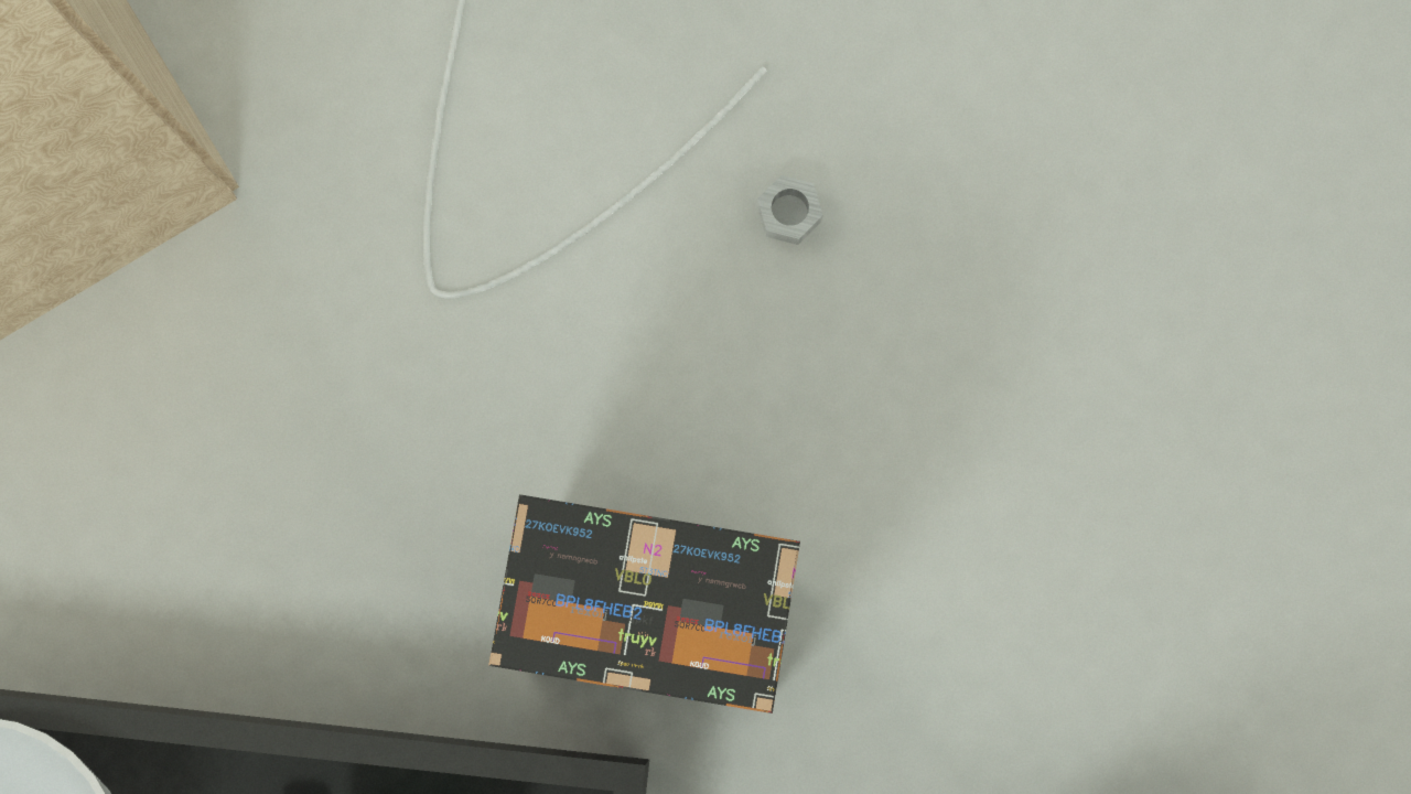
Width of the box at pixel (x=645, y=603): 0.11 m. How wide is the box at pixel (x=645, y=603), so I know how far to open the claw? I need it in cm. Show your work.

Actual size ≈ 11.0 cm, as given
There's nothing to calculate: the width is 11.0 cm.
